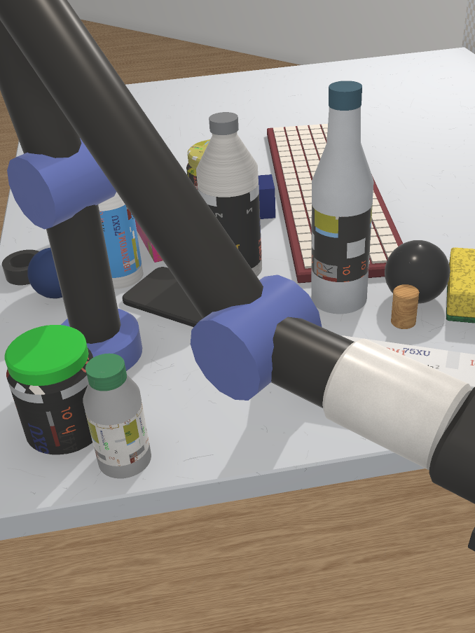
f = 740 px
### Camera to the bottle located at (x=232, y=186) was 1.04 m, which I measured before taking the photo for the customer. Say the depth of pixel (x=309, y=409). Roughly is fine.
0.9 m

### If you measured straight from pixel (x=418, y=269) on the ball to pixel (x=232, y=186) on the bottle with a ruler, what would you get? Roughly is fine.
0.28 m

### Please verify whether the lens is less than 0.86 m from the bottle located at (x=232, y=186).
no

